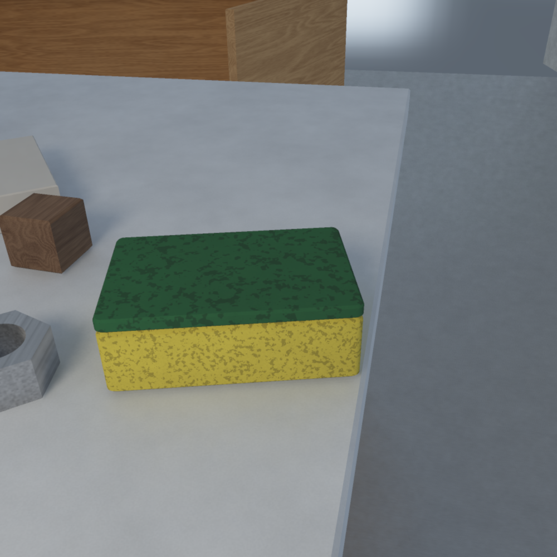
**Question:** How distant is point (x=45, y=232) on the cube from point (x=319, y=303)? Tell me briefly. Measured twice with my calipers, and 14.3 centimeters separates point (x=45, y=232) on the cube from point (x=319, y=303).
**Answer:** I get 14.3 centimeters.

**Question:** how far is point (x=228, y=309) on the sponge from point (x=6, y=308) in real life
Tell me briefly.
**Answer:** I get 11.9 centimeters.

